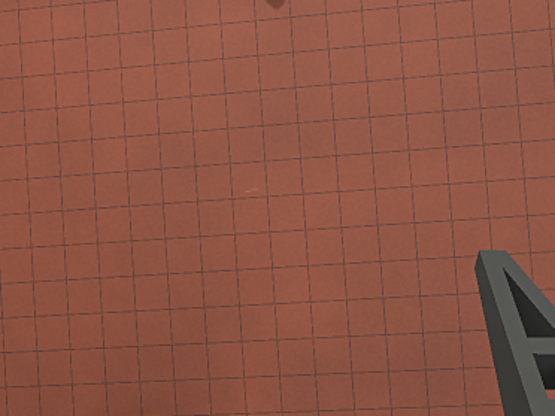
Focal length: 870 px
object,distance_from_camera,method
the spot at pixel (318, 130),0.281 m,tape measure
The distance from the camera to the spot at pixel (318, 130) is 0.281 m.
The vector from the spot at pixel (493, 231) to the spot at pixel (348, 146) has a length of 0.052 m.
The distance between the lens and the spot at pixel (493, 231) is 0.275 m.
